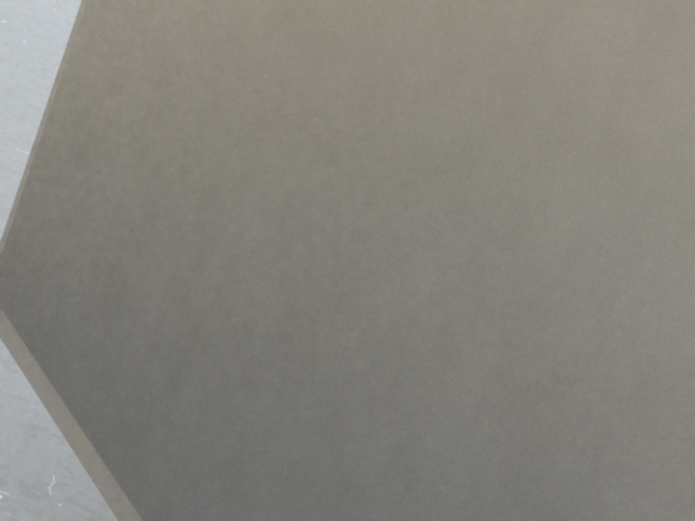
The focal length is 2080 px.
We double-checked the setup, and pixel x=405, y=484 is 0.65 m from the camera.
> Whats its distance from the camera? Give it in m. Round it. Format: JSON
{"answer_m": 0.65}
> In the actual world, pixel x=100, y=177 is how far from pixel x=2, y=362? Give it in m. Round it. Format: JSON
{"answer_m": 0.31}
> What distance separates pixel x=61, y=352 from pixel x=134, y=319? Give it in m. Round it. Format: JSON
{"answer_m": 0.08}
